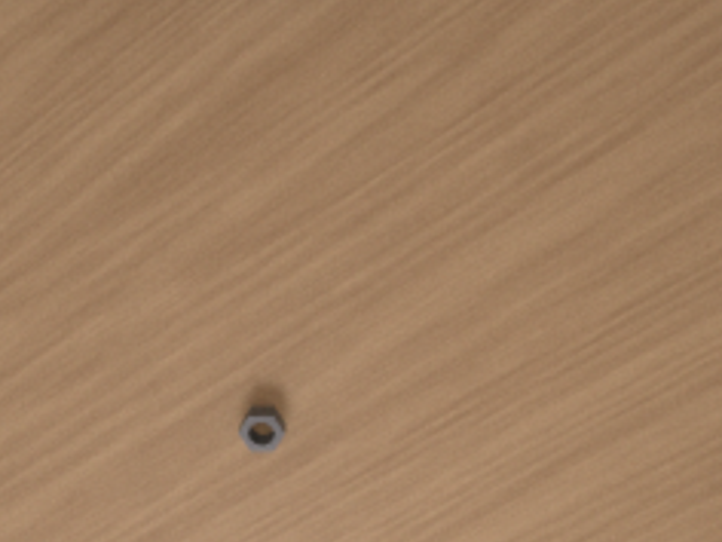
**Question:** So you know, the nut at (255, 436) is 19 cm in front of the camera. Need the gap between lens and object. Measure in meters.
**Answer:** 0.19 m

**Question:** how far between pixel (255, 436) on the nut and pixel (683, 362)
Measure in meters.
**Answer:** About 0.102 m

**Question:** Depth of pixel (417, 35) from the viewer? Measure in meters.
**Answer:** About 0.164 m

